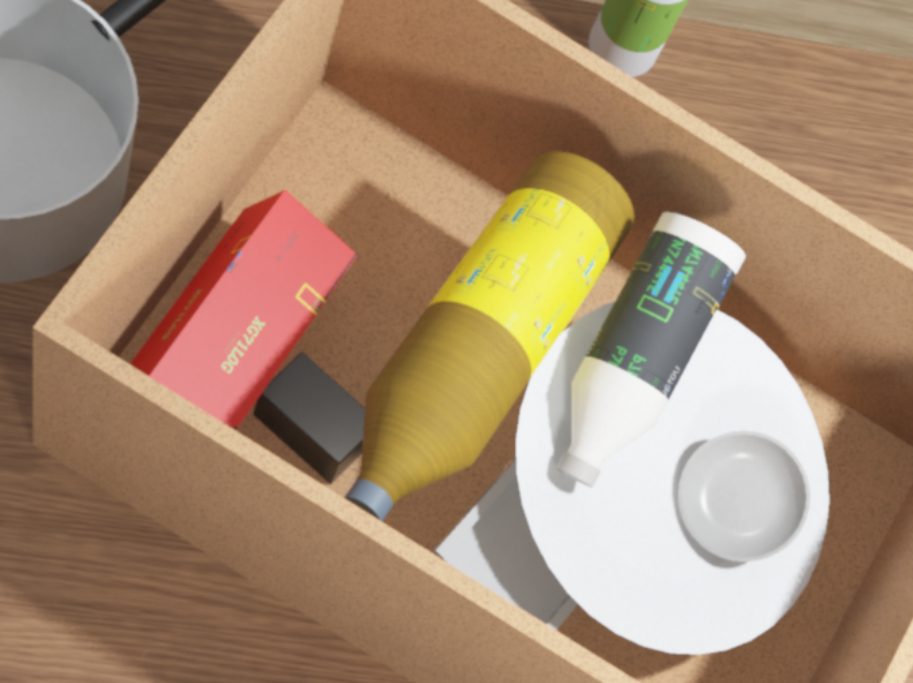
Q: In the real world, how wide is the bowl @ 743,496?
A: 10 centimetres.
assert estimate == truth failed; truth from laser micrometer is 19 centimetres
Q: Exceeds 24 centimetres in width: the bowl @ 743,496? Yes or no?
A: No.
